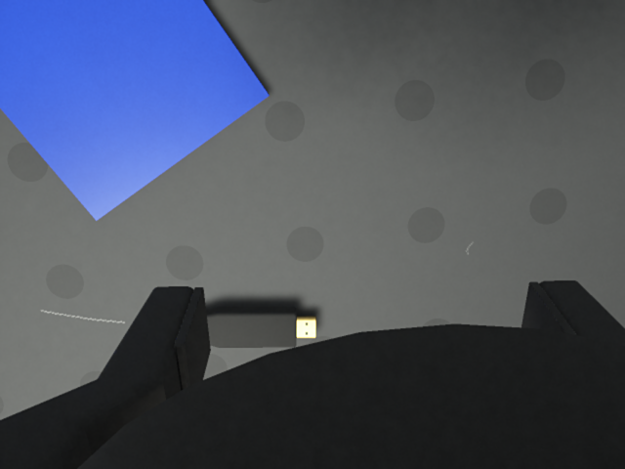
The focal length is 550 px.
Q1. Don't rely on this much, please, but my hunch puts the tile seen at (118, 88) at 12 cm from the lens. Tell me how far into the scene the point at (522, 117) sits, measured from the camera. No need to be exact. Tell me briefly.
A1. I'd estimate 18 cm.

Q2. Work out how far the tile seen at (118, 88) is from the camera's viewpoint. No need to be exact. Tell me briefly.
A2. Depth: 17 cm.

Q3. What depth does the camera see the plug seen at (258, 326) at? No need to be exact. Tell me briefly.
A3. Looks like 19 cm.

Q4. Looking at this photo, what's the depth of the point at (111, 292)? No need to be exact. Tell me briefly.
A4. Depth: 19 cm.

